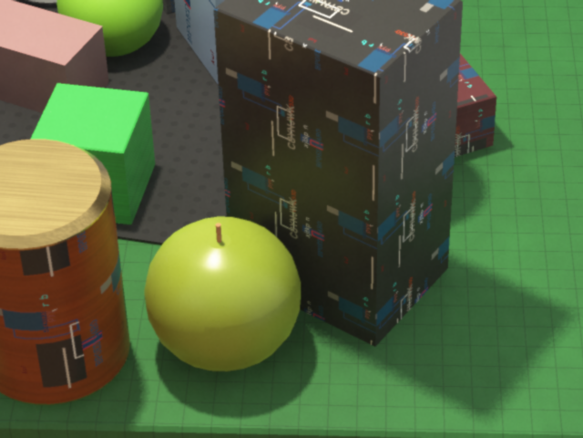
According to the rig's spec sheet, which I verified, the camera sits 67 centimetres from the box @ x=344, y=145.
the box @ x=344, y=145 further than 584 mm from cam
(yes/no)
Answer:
Yes
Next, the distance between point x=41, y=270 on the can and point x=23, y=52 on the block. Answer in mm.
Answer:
206 mm
